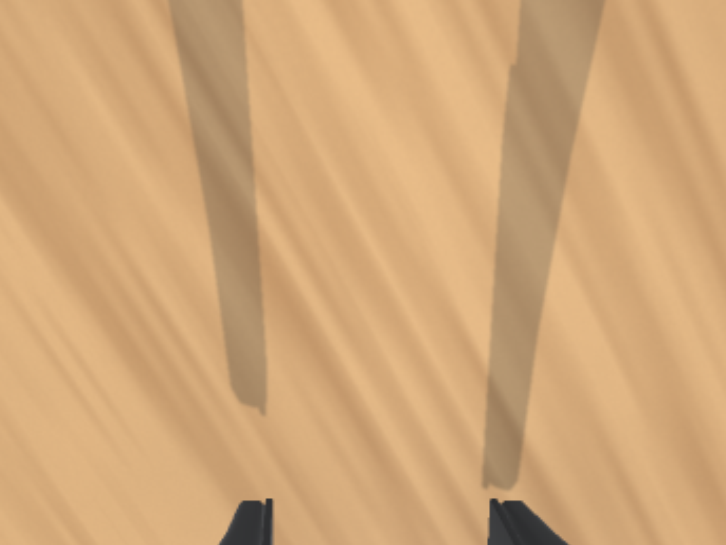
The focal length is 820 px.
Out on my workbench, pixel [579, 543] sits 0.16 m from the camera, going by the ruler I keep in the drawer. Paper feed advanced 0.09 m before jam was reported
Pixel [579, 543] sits 0.16 m from the camera.
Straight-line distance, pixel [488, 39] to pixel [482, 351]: 0.05 m.
